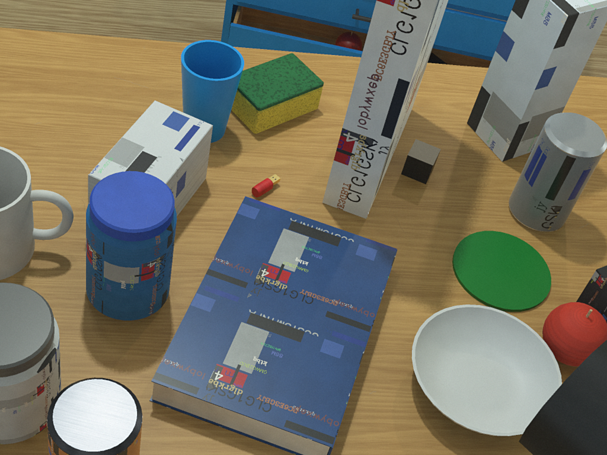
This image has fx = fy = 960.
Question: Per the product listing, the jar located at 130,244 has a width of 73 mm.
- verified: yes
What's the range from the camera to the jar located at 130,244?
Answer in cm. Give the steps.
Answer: Physical size = 7.3 cm, as given
Edge pixels: (86, 245), (173, 245)
Apparent size = 173 − 86 = 87 px
Depth = focal length × physical size ÷ apparent size = 960 × 7.3 ÷ 87 = 80.6 cm
